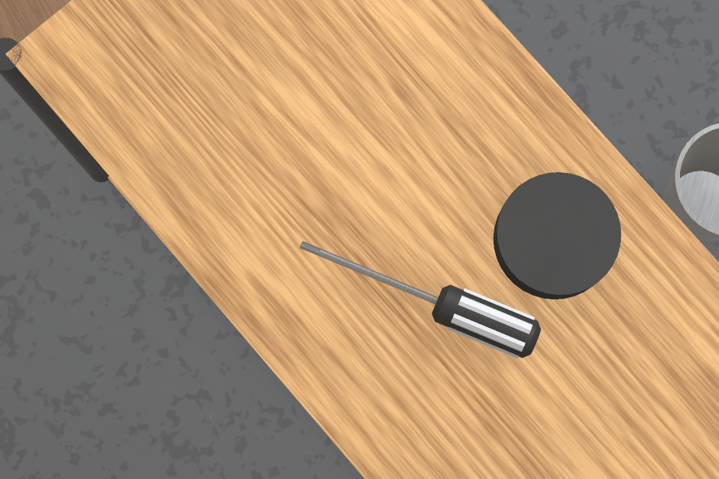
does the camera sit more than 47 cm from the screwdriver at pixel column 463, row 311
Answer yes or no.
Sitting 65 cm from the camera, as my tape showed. yes
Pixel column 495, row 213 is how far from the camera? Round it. The depth is 67 cm.
